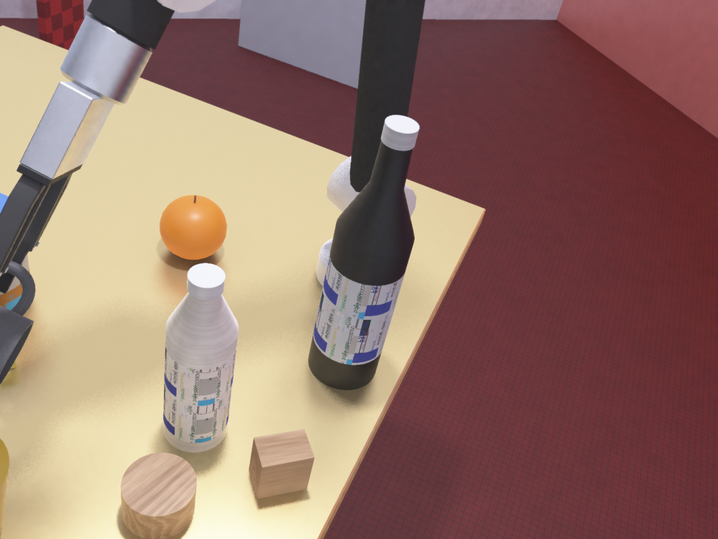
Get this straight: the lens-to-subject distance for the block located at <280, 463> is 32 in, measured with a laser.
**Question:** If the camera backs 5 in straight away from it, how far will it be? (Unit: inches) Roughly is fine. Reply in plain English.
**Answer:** Going by the figure you gave, it's 37 in.

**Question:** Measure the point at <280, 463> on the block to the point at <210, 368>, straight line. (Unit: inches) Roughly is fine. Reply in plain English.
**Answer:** The distance from the point at <280, 463> on the block to the point at <210, 368> is 5 in.

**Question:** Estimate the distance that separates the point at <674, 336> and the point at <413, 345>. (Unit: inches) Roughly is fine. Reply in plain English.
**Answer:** The 3D distance between the point at <674, 336> and the point at <413, 345> comes to 81 in.

